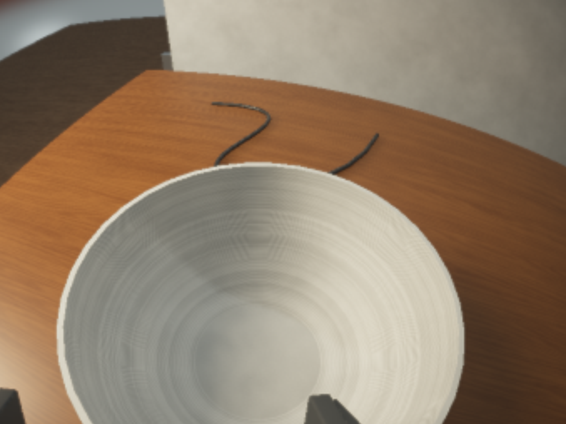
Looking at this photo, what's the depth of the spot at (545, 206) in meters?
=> That's 0.358 m.
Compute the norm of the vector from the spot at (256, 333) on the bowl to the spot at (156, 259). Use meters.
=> Estimated: 0.076 m.
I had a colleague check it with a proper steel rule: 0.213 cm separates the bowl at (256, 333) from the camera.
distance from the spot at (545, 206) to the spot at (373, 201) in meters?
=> The distance is about 0.3 m.
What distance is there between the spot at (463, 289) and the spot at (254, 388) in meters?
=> About 0.177 m.
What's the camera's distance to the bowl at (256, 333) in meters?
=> That 0.213 cm doesn't fit this picture. I'd estimate 0.213 m.
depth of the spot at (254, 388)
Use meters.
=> Estimated at 0.186 m.
